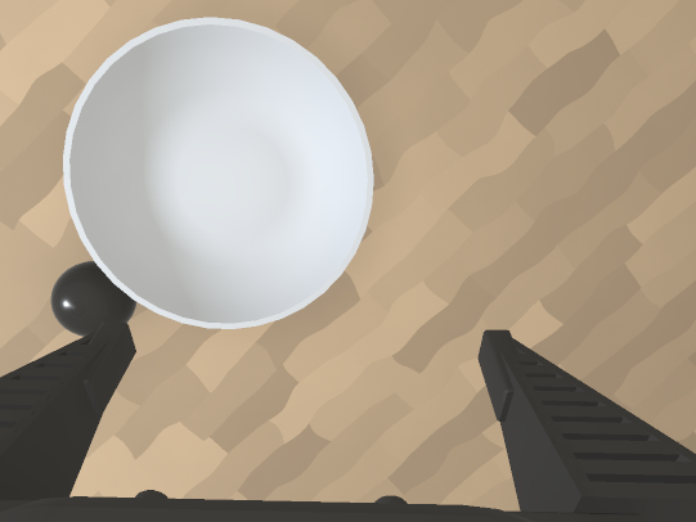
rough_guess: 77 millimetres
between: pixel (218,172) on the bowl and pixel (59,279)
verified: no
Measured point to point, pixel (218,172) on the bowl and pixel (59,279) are 95 millimetres apart.
